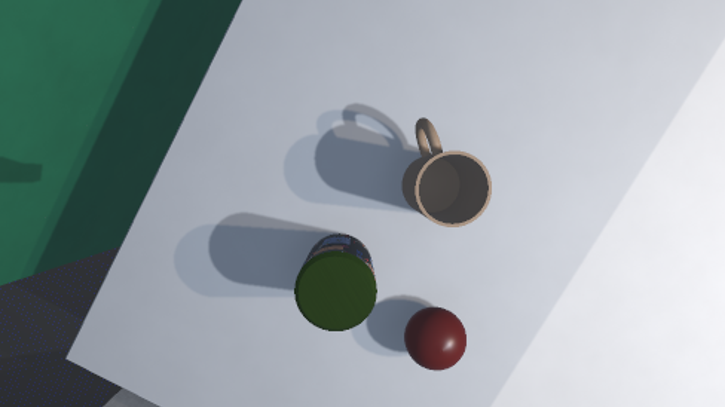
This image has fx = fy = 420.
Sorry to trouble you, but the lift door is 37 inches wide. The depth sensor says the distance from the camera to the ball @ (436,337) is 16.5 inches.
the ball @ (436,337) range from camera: 16.5 inches.
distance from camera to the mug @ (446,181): 18.4 inches.
